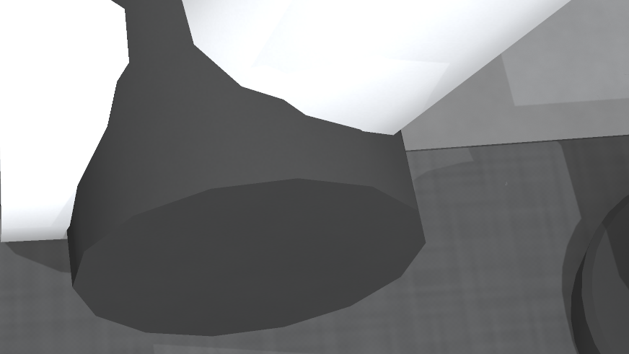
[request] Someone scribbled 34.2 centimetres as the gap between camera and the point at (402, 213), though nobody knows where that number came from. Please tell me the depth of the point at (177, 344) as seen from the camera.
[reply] 73.8 centimetres
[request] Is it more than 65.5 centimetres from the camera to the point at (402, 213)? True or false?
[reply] false
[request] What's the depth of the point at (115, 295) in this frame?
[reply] 45.8 centimetres
